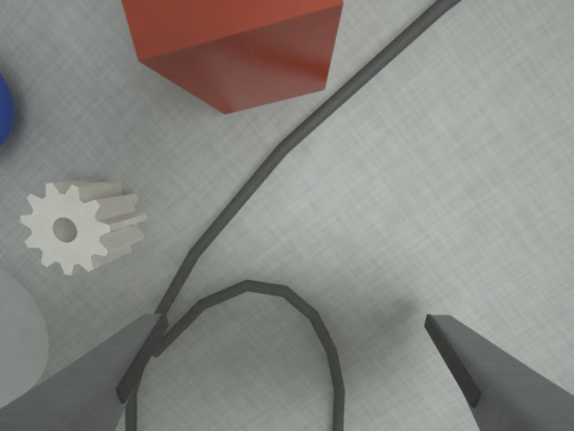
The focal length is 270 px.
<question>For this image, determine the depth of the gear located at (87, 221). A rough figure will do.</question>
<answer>About 0.1m</answer>
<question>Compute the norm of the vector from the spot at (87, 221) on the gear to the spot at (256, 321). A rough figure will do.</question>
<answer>About 0.08m</answer>
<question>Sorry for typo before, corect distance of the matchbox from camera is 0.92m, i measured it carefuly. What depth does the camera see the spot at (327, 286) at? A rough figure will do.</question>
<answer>About 0.12m</answer>
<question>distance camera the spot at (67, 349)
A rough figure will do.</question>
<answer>About 0.14m</answer>
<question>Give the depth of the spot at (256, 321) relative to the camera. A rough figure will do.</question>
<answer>About 0.13m</answer>
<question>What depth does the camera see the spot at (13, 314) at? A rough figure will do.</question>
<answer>About 0.12m</answer>
